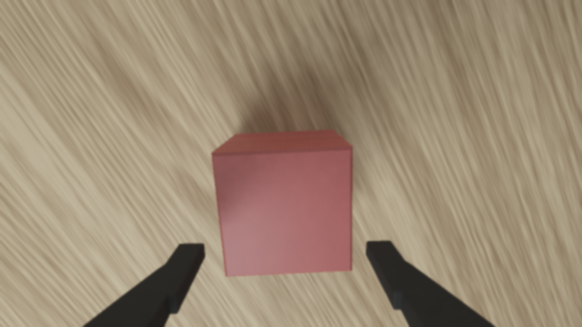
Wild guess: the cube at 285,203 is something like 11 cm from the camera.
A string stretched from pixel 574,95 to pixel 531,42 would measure 5 cm.
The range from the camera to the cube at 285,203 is 13 cm.
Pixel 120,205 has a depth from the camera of 20 cm.
